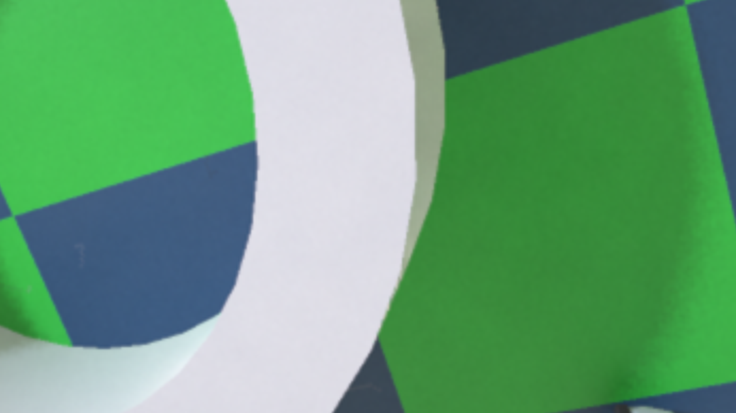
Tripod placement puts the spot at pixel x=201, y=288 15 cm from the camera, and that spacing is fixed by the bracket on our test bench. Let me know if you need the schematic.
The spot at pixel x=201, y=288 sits 15 cm from the camera.
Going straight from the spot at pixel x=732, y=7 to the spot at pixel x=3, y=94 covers 12.3 cm.
